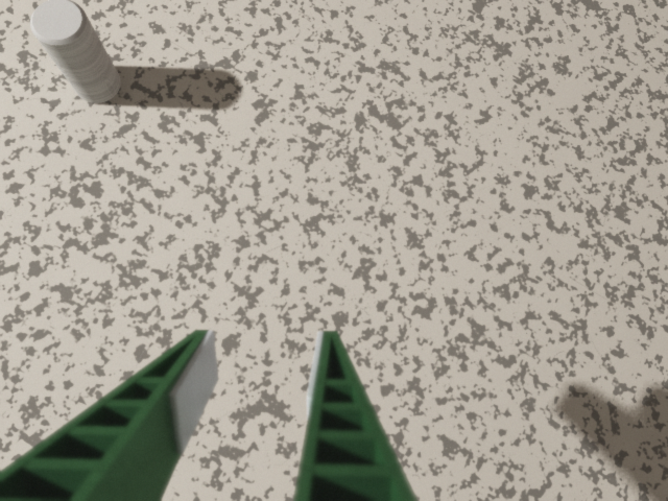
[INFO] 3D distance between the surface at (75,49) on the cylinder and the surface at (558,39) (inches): 9.4
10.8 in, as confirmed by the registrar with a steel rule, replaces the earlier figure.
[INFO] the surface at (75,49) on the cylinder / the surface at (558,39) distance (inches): 10.8
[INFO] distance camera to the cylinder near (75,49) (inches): 9.4
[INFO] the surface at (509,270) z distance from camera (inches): 11
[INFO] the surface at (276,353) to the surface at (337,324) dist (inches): 1.4
